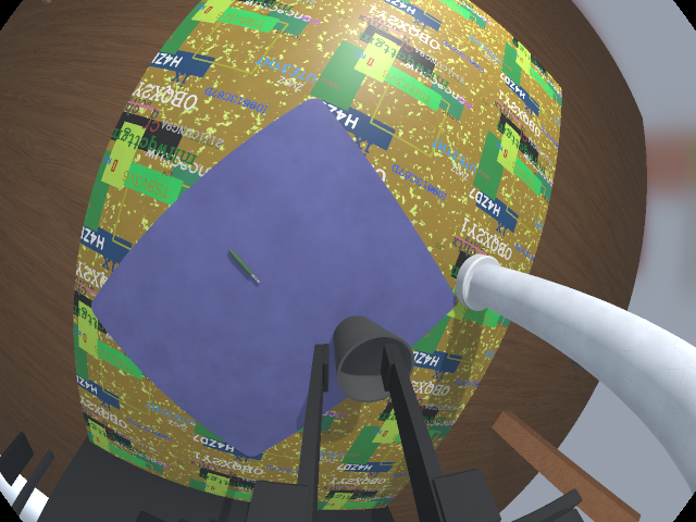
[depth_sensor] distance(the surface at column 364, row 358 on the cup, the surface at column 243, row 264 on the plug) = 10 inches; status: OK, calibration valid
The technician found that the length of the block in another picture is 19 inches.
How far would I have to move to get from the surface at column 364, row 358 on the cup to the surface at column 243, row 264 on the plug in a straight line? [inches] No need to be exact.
10 inches.
